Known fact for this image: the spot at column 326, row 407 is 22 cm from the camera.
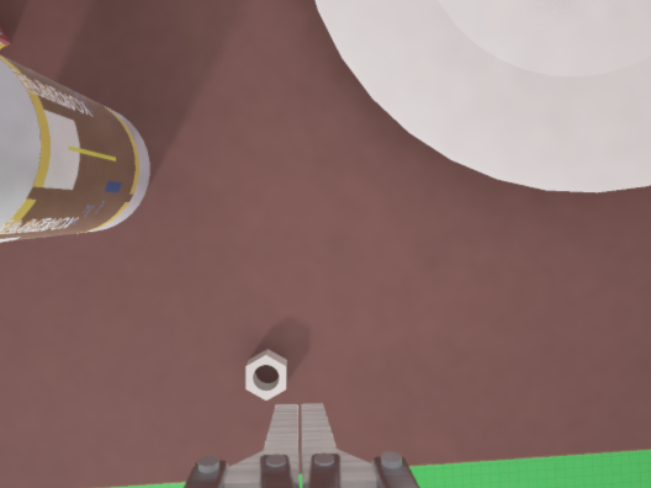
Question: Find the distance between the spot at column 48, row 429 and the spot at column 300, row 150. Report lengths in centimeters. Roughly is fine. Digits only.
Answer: 17

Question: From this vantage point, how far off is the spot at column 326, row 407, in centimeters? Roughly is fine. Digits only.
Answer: 22

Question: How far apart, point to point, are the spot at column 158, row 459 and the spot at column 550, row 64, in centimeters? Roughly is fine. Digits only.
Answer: 24

